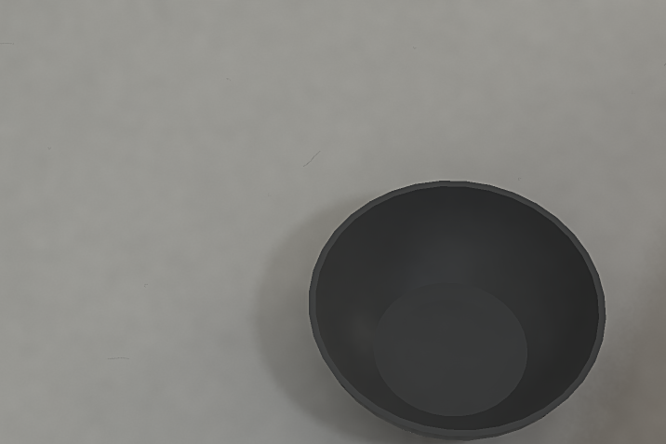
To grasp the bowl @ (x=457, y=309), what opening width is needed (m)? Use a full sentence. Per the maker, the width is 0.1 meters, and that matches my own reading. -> Width-wise, the bowl @ (x=457, y=309) comes in at 0.1 meters.
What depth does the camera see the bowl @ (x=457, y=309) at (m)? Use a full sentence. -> Along the camera's viewing axis, the bowl @ (x=457, y=309) is 0.97 meters out.
